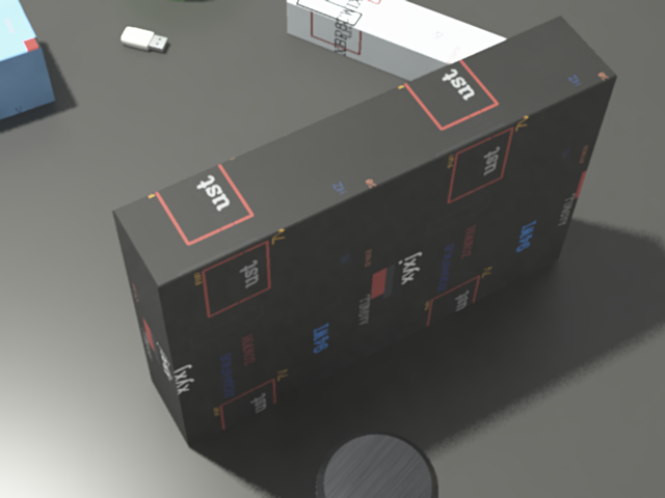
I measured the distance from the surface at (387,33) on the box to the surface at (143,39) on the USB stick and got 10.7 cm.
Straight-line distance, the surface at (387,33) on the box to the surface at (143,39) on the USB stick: 10.7 cm.
